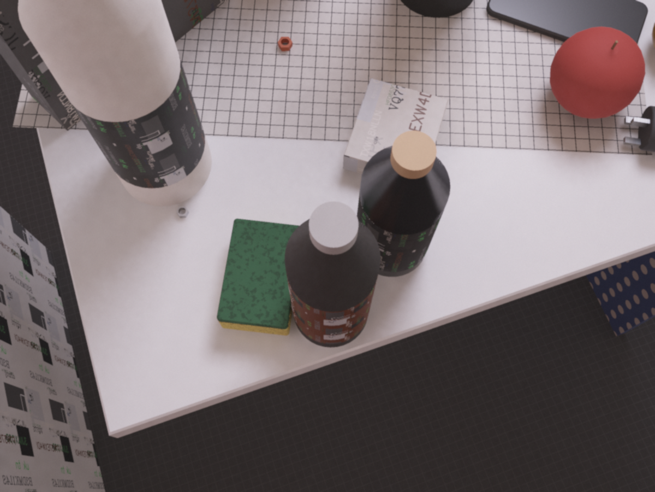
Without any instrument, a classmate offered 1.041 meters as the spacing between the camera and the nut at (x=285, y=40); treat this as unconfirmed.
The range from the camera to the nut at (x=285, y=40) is 0.711 meters.
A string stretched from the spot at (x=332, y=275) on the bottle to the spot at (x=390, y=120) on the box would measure 0.246 meters.
